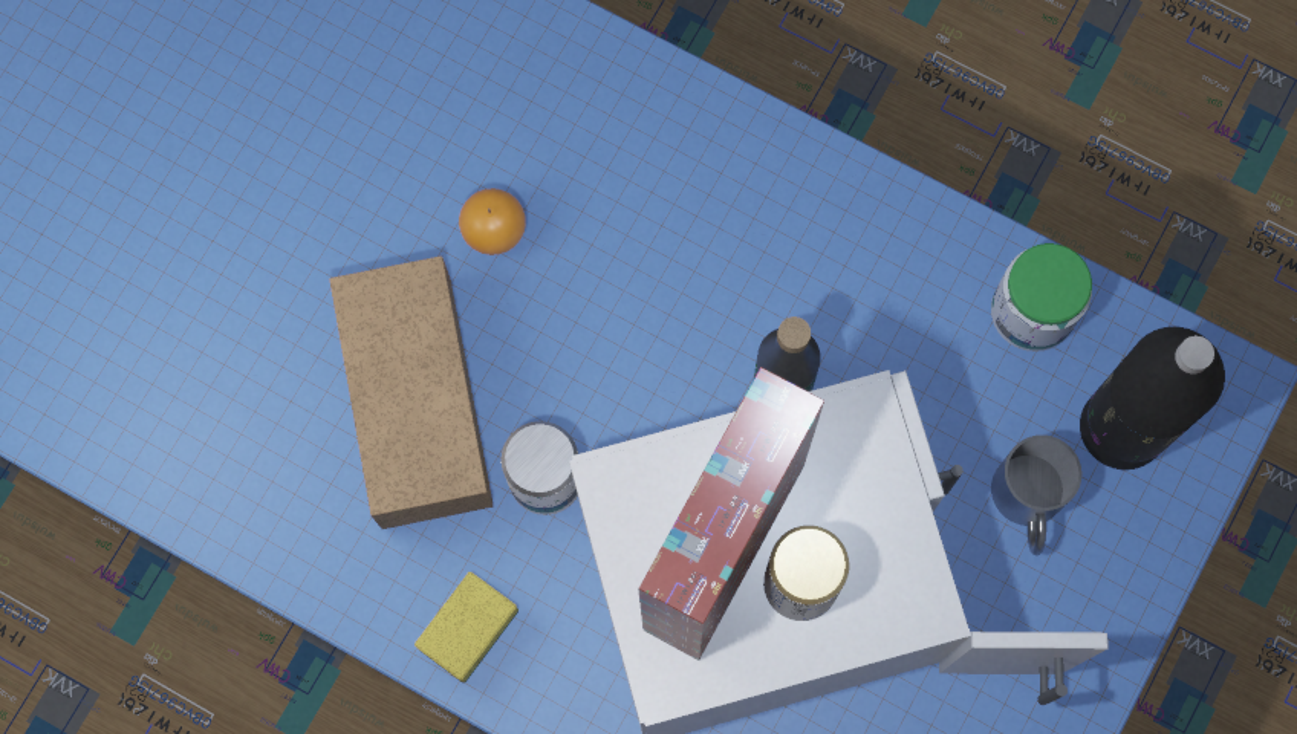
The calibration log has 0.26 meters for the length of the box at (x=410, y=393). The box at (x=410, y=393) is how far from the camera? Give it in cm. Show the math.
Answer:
Actual size = 26.0 cm (your figure)
Edges: (386, 266), (433, 519)
Size in pixels = √((433 − 386)² + (519 − 266)²) = 257 px
Focal length ≈ 2140 px
Depth = focal length × actual size ÷ size in pixels = 2140 × 26.0 ÷ 257 = 216.5 cm
